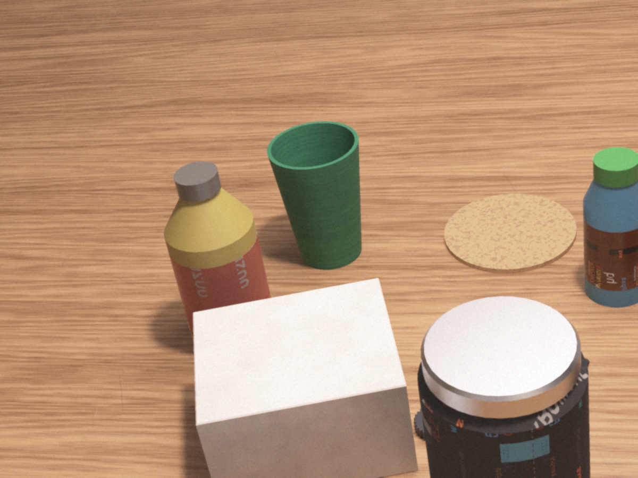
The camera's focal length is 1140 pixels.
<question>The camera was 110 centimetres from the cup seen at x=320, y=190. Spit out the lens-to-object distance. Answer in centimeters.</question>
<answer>The camera is 110 centimetres from the cup seen at x=320, y=190.</answer>
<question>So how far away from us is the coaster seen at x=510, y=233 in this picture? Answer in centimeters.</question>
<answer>It's 116.4 centimetres away.</answer>
